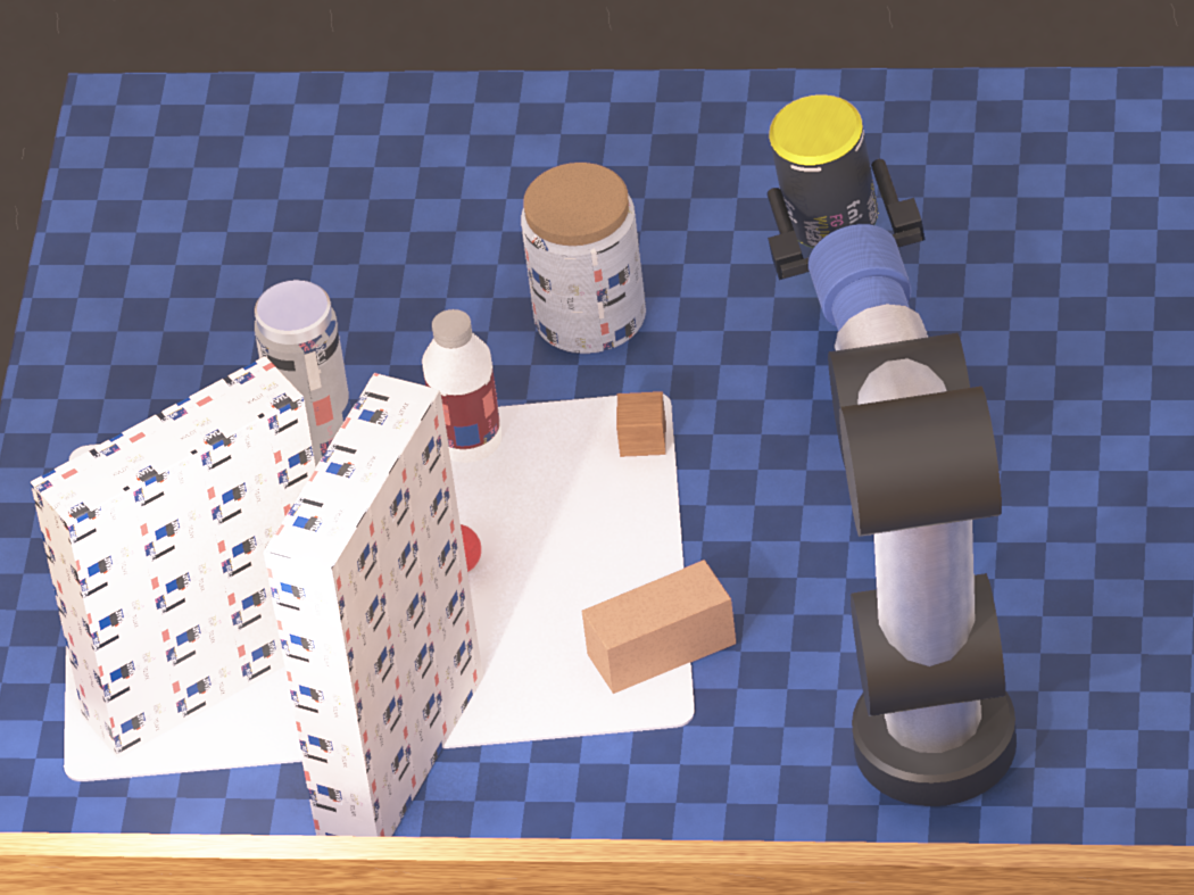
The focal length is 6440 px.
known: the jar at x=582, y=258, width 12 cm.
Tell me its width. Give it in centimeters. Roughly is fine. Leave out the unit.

12

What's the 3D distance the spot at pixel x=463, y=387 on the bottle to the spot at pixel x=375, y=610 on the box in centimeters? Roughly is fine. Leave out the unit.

52

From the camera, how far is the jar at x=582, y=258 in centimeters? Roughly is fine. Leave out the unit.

691

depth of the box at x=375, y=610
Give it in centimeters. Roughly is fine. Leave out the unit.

638

